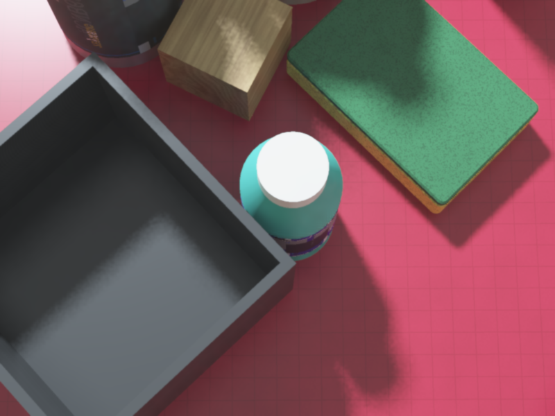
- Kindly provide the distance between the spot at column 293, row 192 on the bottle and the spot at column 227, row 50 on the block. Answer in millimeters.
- 104 millimeters
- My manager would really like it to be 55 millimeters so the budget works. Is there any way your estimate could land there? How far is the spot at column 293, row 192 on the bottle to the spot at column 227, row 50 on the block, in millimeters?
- 104 millimeters
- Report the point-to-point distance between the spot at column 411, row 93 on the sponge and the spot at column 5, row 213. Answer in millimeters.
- 213 millimeters
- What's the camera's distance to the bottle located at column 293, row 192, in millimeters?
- 465 millimeters
